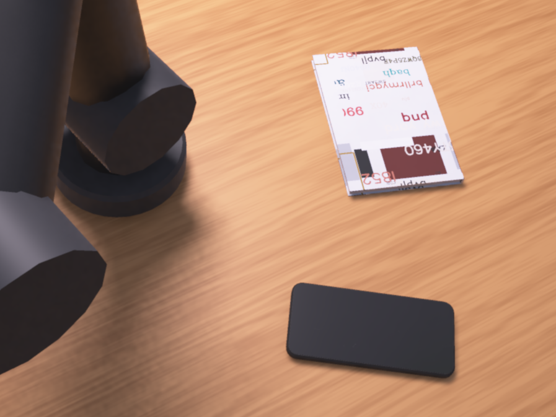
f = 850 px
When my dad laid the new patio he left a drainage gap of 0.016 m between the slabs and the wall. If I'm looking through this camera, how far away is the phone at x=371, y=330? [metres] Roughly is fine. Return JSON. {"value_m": 0.76}
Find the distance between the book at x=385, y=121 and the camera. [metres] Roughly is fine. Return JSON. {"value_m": 0.88}
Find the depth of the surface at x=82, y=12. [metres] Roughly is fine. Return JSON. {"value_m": 0.58}
